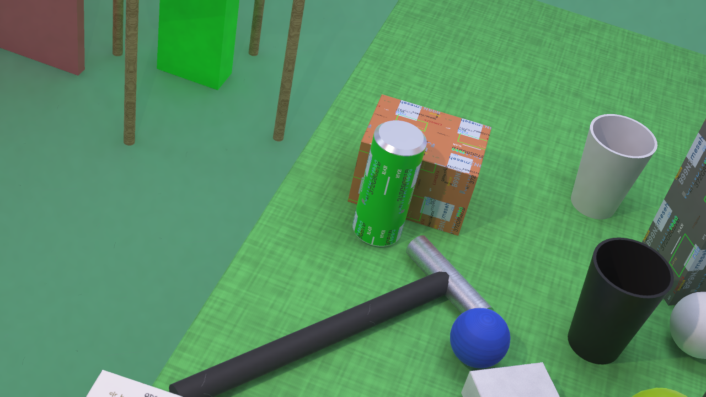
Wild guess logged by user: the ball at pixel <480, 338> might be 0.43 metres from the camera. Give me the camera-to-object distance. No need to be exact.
It's about 0.91 metres away.
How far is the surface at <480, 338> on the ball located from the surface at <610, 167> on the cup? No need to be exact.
I'd say 0.29 metres.
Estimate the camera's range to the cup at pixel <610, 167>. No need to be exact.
Looks like 1.08 metres.
